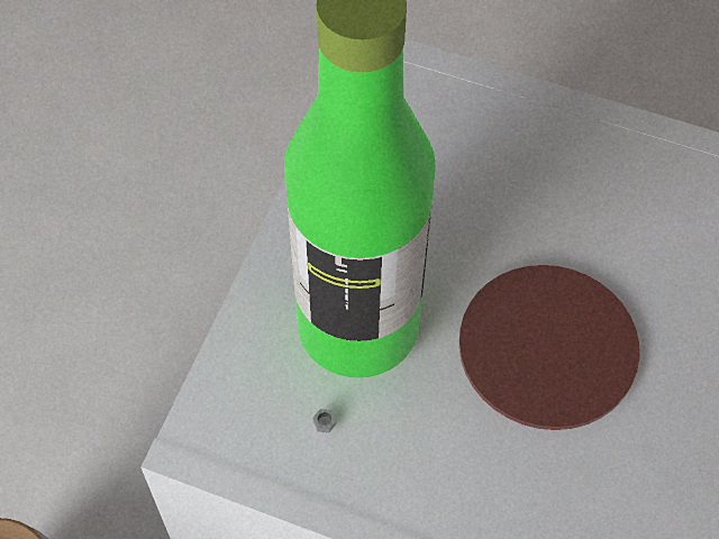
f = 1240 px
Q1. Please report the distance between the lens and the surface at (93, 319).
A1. Looks like 93.8 cm.

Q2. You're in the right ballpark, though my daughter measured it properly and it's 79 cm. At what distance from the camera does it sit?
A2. From what you told me, 79 cm.

